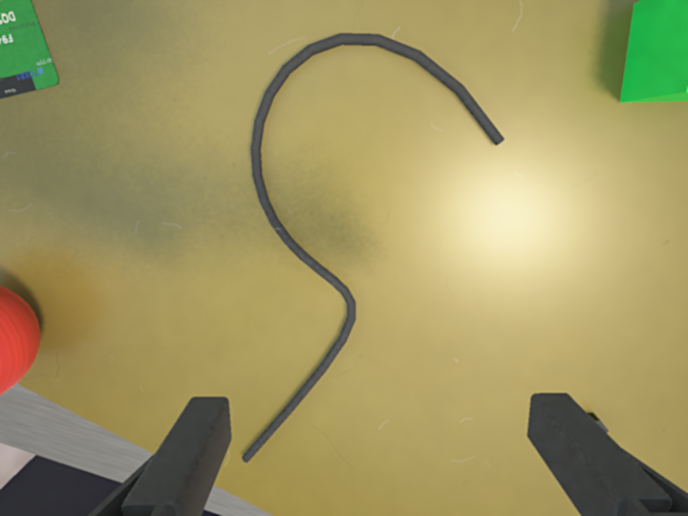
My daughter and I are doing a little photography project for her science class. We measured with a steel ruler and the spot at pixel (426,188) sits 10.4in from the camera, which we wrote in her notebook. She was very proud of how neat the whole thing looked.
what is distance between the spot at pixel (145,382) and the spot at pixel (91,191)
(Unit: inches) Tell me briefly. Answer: 5.4in
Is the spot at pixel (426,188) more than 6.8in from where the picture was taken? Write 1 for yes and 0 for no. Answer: 1
